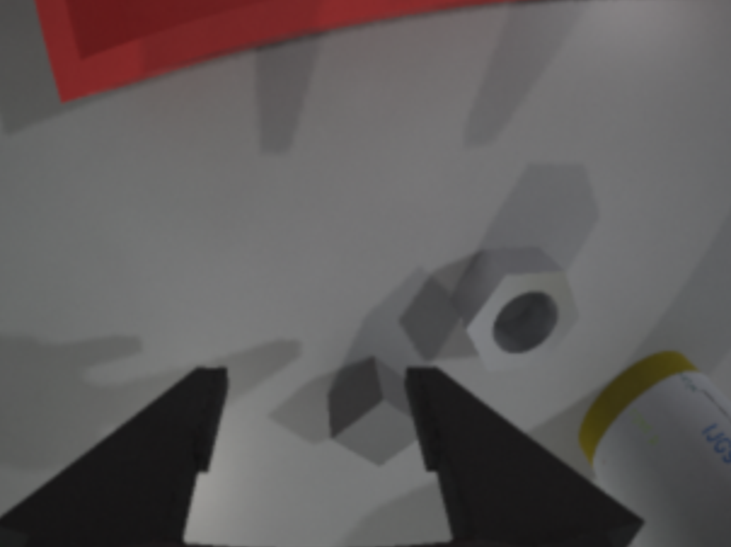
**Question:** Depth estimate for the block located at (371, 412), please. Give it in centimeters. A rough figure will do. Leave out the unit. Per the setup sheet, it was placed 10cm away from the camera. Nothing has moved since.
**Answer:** 10

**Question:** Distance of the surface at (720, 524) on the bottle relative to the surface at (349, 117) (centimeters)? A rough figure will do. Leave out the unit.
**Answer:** 12

